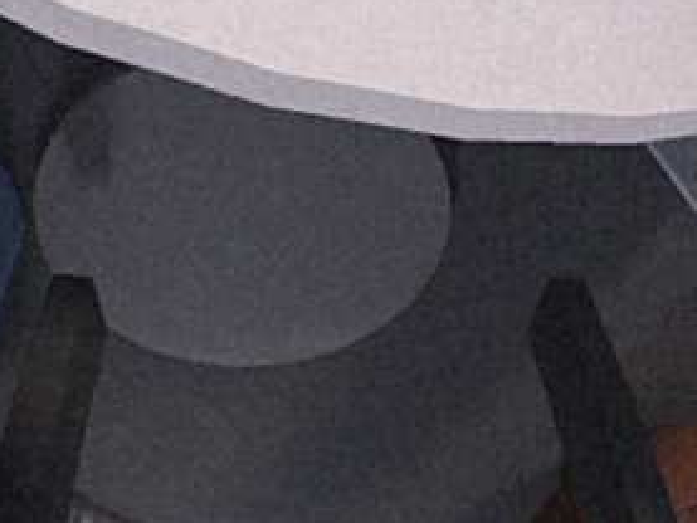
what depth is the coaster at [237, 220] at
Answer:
approximately 12.5 cm
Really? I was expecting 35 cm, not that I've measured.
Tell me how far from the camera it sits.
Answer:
approximately 12.5 cm
